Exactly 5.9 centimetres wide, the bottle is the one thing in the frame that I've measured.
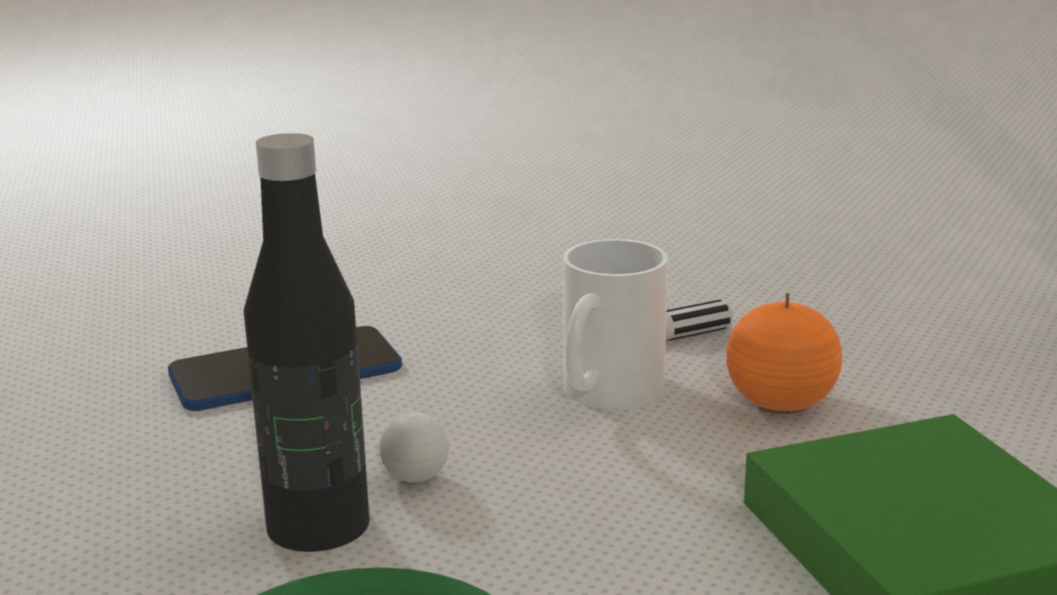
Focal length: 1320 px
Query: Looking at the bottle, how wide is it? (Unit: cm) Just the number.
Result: 5.9
